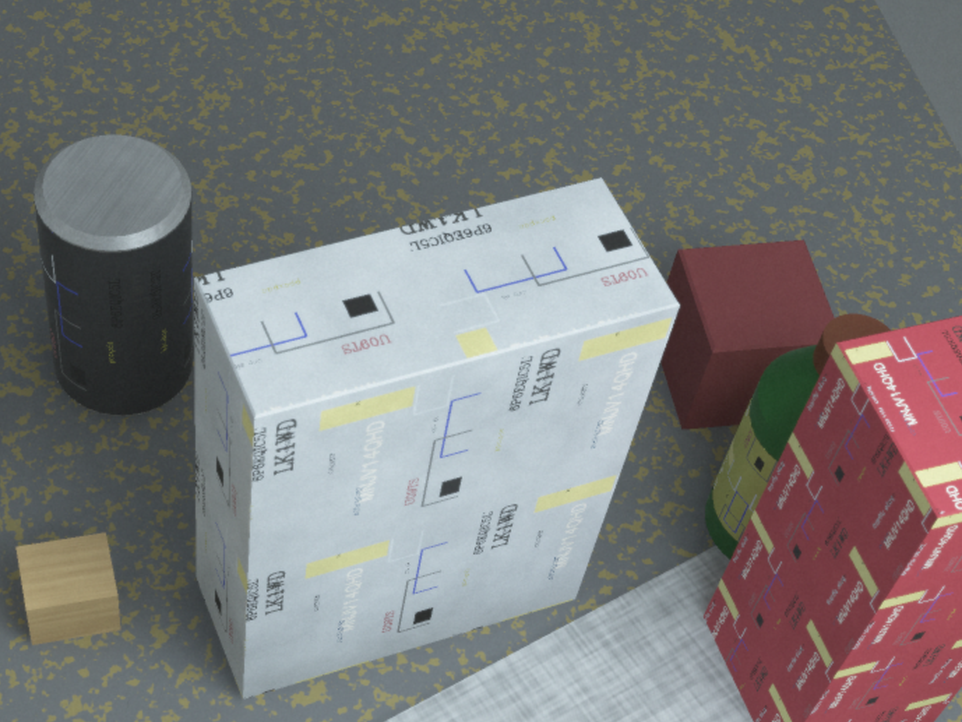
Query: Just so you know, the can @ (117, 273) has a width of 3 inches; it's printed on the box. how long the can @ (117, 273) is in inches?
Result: 6.2 inches
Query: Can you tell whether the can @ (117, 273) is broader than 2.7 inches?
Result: yes
